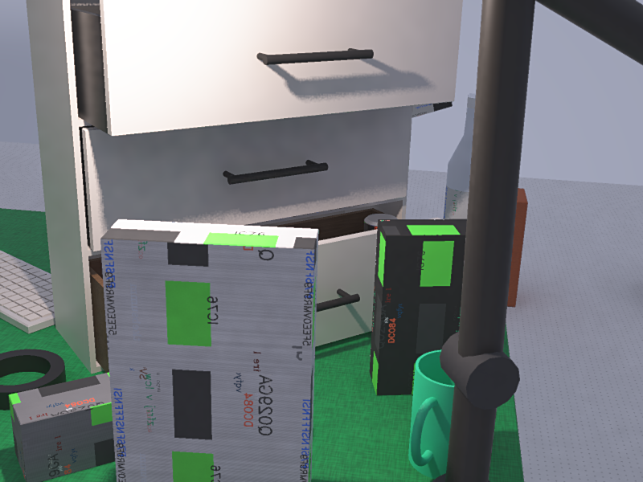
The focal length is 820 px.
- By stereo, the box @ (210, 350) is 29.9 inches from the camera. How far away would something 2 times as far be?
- 59.8 inches
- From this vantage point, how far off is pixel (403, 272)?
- roughly 38.2 inches
